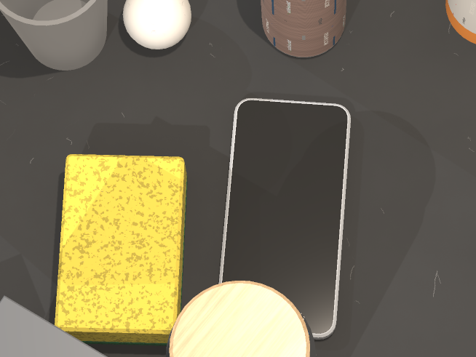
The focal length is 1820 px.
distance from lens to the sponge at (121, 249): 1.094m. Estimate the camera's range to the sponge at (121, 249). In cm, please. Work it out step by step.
Distance = 109.4 cm, as given
So the depth is 109.4 cm.
